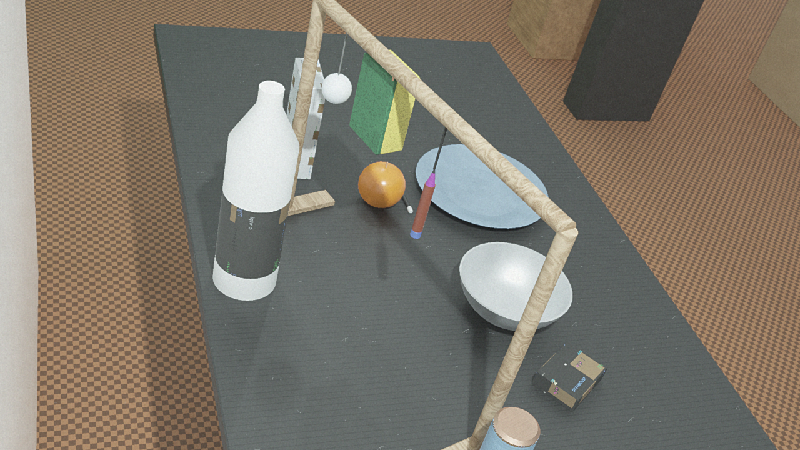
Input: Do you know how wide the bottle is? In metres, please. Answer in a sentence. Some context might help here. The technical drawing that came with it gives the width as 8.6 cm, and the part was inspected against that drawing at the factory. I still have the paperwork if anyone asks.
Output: It's 0.086 m.
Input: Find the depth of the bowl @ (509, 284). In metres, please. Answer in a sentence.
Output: The depth is 1.359 m.
